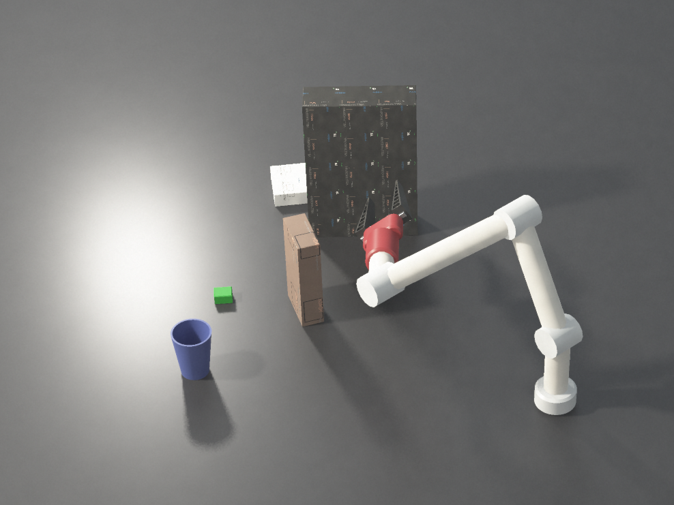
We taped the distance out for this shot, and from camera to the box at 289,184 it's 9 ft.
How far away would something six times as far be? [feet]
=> 54 ft
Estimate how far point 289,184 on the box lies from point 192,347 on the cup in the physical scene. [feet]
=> 1.3 ft
